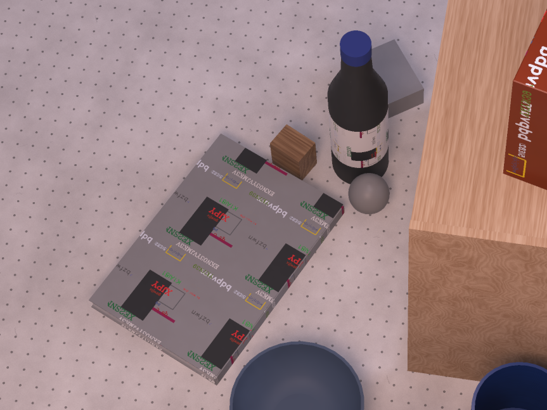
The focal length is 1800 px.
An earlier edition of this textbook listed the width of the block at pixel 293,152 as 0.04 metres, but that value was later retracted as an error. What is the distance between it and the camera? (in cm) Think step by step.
Real size: about 5.4 cm
Endpoints: (273, 139), (314, 166)
Apparent size = sqrt((314 - 273)^2 + (166 - 139)^2) = 49 px
Distance = focal length * real size / apparent size = 1800 * 5.4 / 49 = 198.4 cm
